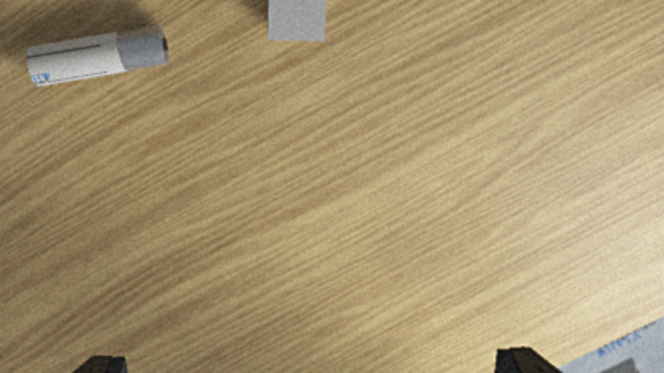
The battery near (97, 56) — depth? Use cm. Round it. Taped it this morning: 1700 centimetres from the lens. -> I think there's been a mix-up: it looks like 41 centimetres, not 1700 centimetres.
